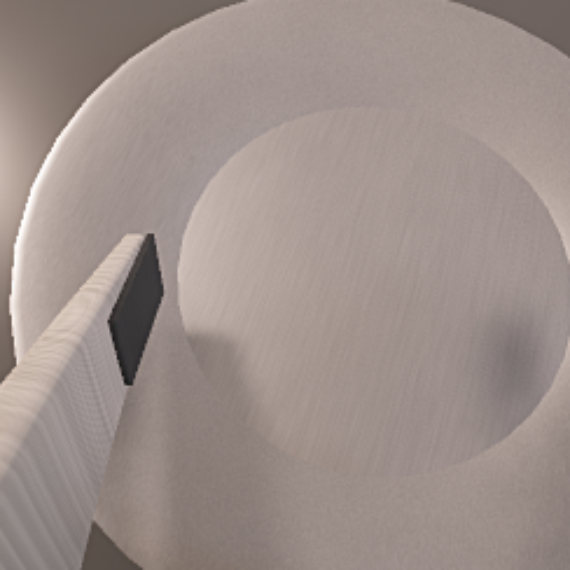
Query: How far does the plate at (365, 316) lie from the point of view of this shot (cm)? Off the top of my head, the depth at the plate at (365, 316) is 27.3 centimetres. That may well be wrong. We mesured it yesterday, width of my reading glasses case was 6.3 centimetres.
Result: 17 centimetres from the camera.
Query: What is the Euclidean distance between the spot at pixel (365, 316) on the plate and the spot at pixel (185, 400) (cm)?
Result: That's roughly 5.1 centimetres.
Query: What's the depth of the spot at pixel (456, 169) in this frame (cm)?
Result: About 18.7 centimetres from the camera.
